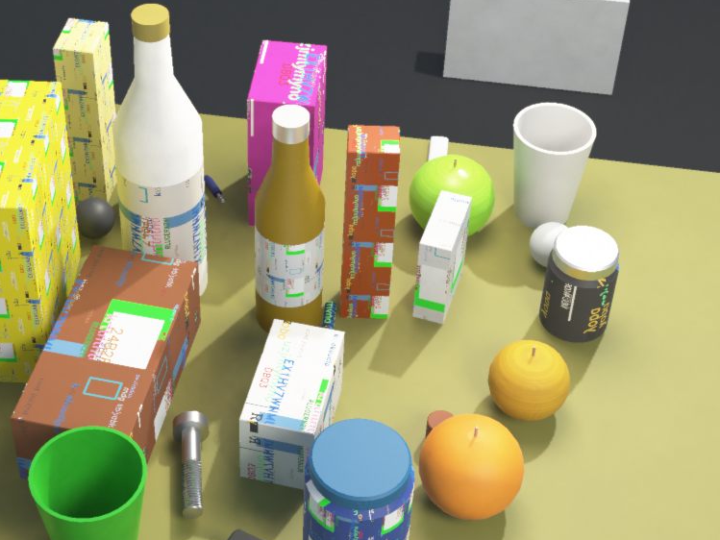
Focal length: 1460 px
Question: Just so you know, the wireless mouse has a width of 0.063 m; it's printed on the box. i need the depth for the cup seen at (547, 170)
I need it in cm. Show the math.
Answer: True span: about 6.4 cm
Edges: (514, 165), (584, 165)
Apparent span = 584 - 514 = 70 px
Distance from the camera = focal length * true span / apparent span = 1460 * 6.4 / 70 = 133.5 cm
